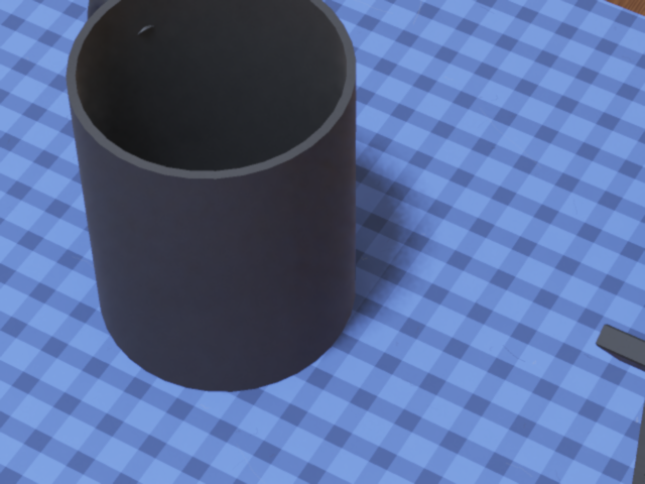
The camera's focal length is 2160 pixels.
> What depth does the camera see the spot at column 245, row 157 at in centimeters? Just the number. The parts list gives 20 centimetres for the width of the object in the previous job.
77.6
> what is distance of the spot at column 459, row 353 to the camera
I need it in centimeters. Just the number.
74.7
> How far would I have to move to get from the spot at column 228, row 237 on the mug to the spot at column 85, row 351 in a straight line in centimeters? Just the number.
10.2
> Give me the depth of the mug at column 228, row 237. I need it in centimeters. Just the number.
67.2
